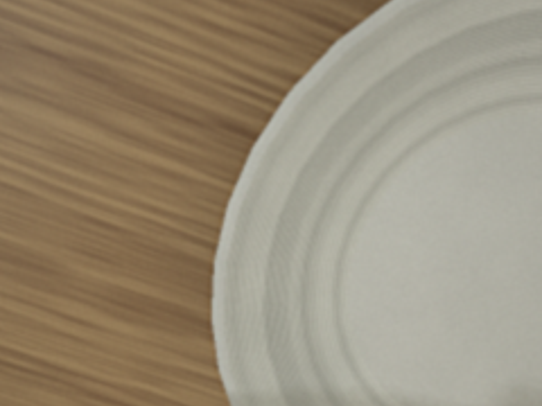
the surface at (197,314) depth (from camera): 194mm
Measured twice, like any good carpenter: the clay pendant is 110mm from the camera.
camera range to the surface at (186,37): 178mm
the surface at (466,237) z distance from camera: 185mm
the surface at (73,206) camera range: 187mm
